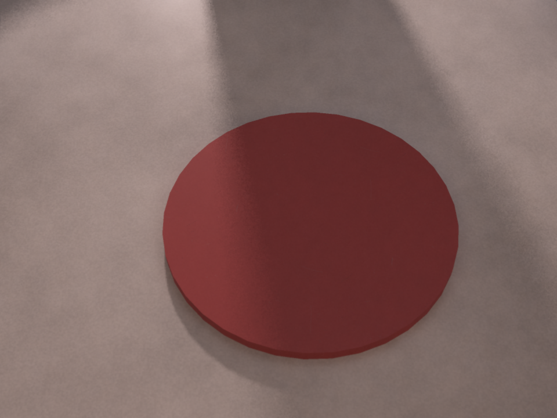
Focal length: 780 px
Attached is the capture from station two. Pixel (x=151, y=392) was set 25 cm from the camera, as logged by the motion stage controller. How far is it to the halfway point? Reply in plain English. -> Going by the figure you gave, it's 12.5 cm.
